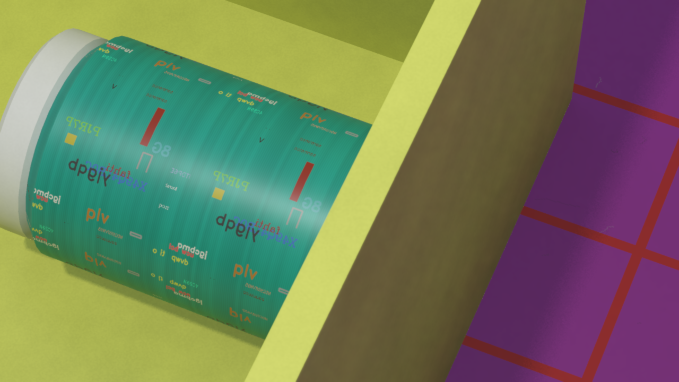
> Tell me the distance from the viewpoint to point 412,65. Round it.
0.56 m
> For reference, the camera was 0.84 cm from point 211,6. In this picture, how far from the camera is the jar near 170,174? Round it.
0.71 m
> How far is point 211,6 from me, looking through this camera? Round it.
About 0.84 m, going by the photo. Is 0.84 cm a typo?
